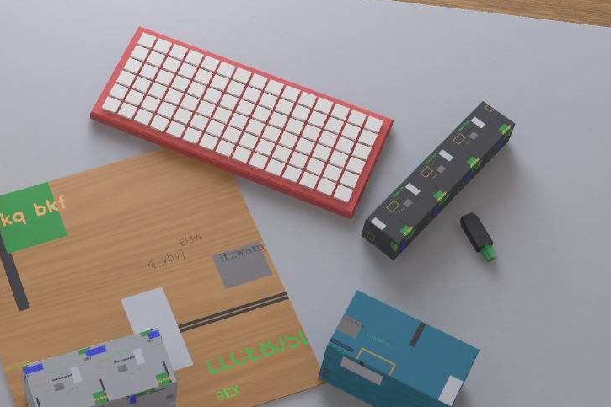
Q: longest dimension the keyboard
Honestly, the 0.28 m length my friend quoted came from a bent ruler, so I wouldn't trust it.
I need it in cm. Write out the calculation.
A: Distance from the camera ~ 170.4 cm
Opposite edges: (115, 70), (373, 169)
Size in the image = sqrt((373 - 115)**2 + (169 - 70)**2) = 276 px
Focal length ~ 1580 px
Real size = distance from the camera * size in the image / focal length = 170.4 * 276 / 1580 = 29.8 cm
